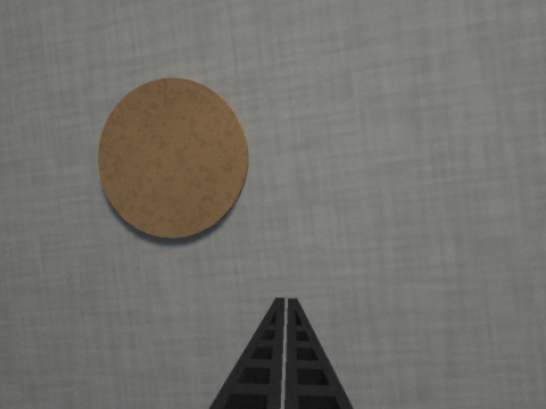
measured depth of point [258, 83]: 15 centimetres
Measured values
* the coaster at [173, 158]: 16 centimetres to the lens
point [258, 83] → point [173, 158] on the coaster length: 6 centimetres
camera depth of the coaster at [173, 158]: 16 centimetres
